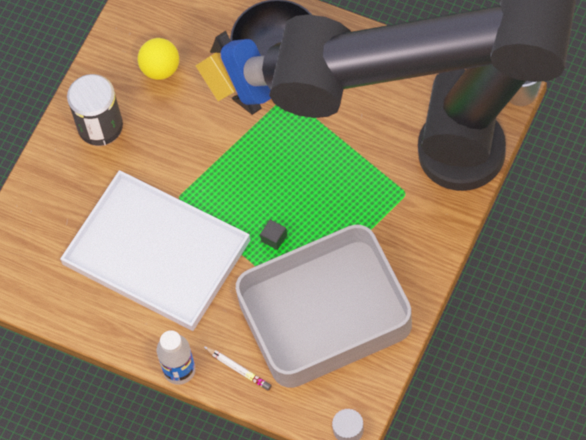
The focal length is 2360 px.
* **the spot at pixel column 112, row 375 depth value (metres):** 4.59
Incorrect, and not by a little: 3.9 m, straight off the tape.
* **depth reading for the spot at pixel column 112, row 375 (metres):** 3.9
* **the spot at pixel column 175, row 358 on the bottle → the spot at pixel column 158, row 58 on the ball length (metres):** 0.45
